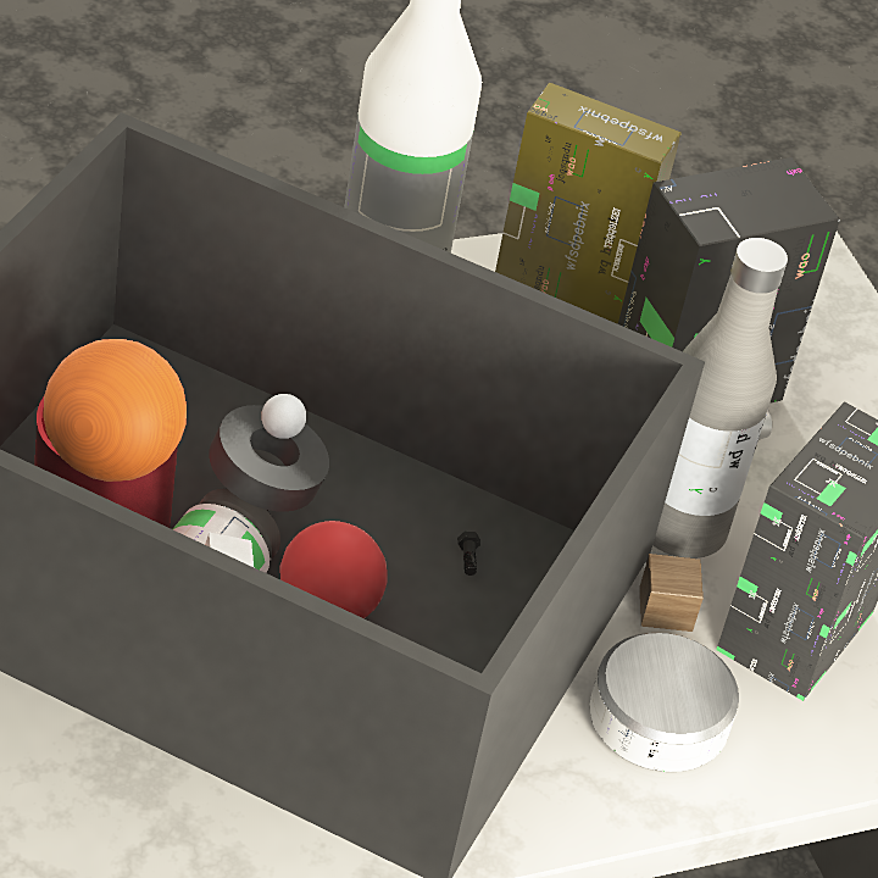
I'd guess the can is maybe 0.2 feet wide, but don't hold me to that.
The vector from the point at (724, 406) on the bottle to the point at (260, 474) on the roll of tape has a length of 0.9 feet.
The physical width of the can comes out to 0.3 feet.
